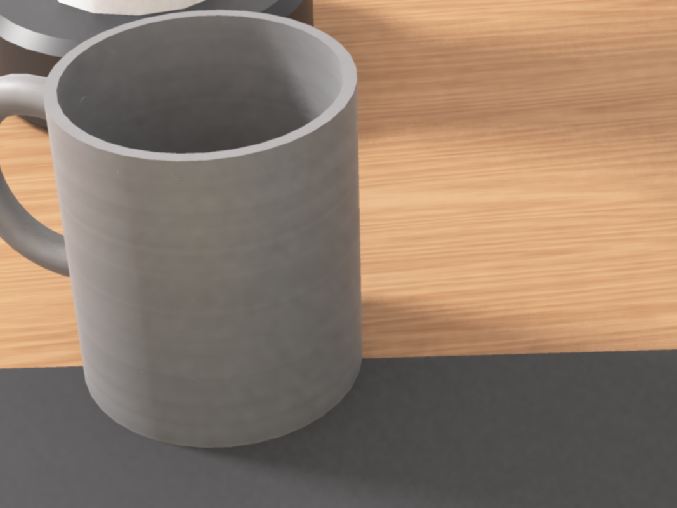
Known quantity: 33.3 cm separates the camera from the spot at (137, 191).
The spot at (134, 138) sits 39.3 cm from the camera.
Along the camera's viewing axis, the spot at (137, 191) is 33.3 cm out.
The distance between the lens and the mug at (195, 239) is 33.8 cm.
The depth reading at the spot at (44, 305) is 42.3 cm.
